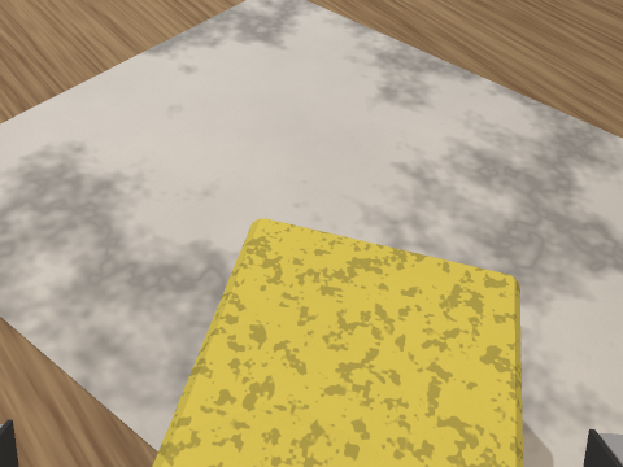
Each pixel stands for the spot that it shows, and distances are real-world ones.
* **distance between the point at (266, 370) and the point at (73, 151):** 135 millimeters
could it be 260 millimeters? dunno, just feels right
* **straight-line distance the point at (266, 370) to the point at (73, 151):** 135 millimeters
